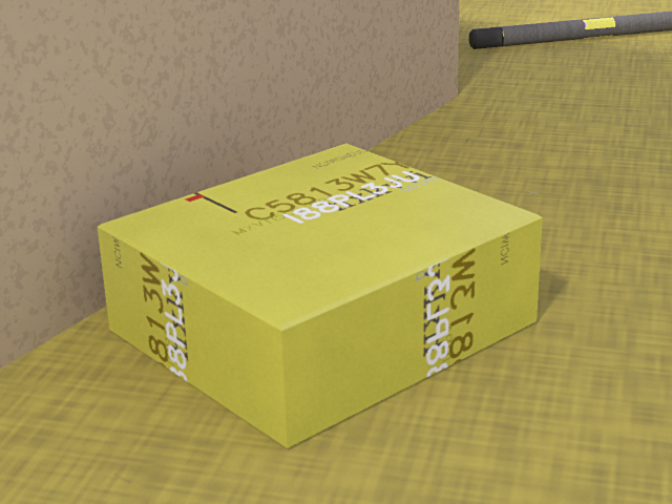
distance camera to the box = 26 cm
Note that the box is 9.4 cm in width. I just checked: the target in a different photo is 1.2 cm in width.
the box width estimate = 9.4 cm
